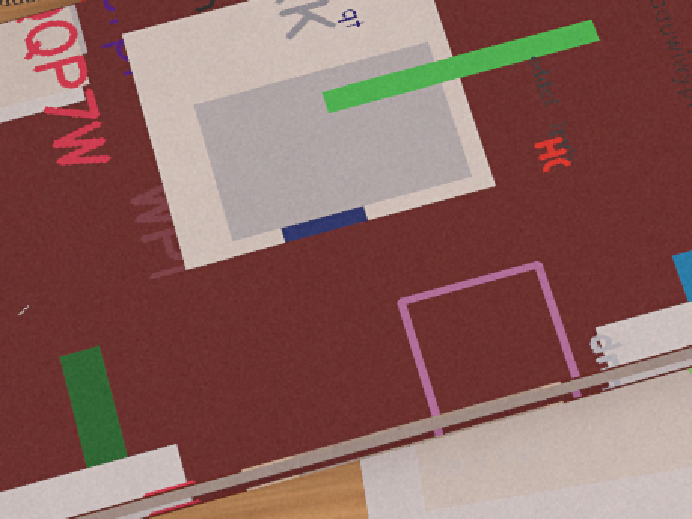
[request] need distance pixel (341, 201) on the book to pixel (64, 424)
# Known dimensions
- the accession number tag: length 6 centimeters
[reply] Approx. 7.4 centimeters.
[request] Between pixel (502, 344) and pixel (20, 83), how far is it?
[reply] Approx. 12.2 centimeters.
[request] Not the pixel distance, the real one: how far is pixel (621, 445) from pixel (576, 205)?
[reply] Approx. 5.2 centimeters.
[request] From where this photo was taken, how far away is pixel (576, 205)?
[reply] Approx. 69.6 centimeters.
